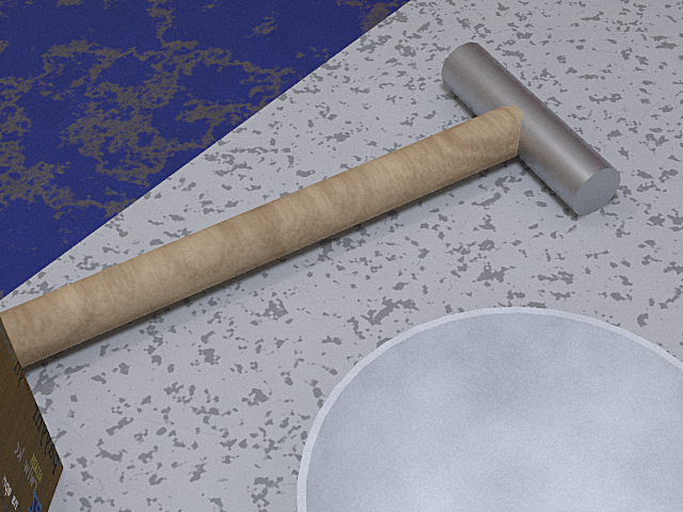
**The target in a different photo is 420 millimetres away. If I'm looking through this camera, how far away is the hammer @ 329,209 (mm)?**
489 millimetres

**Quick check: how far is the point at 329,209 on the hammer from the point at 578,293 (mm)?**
115 millimetres

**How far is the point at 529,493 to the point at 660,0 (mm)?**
333 millimetres

